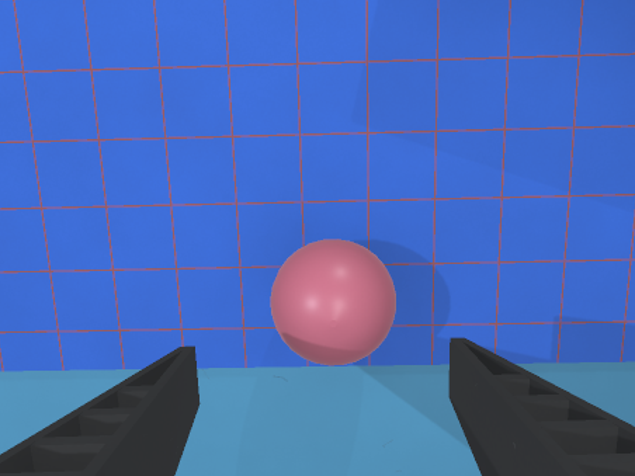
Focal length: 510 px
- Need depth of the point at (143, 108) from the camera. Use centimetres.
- about 18.6 cm
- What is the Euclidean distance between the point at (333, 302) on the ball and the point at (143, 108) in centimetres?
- about 10 cm
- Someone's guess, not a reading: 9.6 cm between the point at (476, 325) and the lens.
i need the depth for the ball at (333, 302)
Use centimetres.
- about 15.4 cm
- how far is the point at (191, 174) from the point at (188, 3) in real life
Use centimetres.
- about 5.9 cm
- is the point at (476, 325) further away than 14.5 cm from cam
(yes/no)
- yes
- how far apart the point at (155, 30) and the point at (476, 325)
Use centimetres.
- about 16.1 cm
